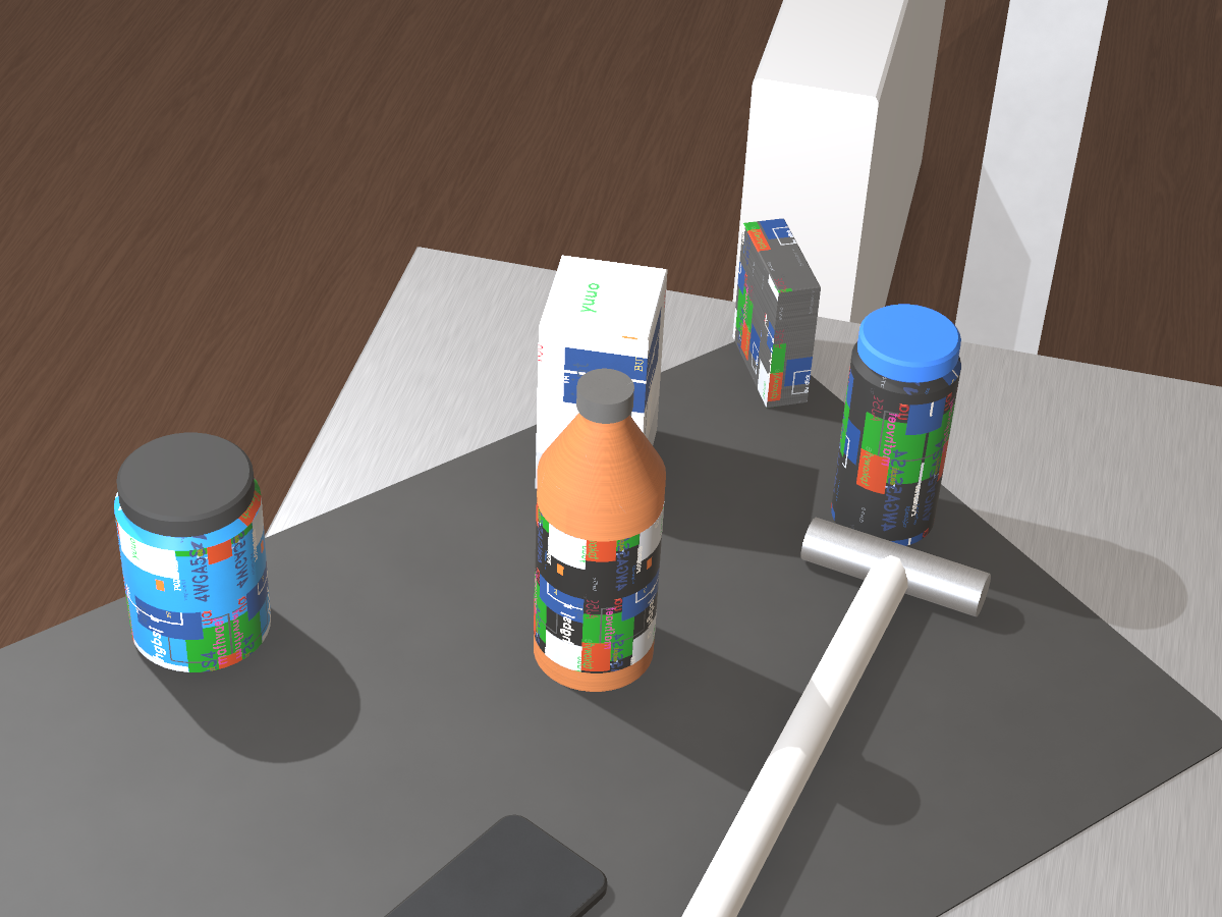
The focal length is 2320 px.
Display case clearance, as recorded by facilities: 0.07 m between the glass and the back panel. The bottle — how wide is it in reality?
0.07 m
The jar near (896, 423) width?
Somewhere near 0.06 m.
